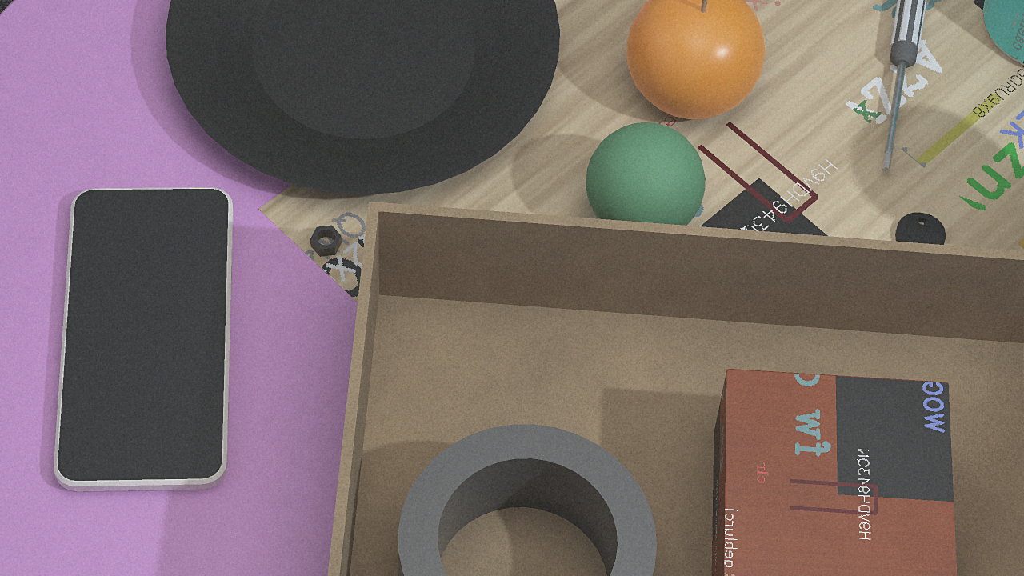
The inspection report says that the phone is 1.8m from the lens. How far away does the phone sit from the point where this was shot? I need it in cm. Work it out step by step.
Depth ≈ 180.0 cm, as given
No estimate is needed, so the answer is 180.0 cm.
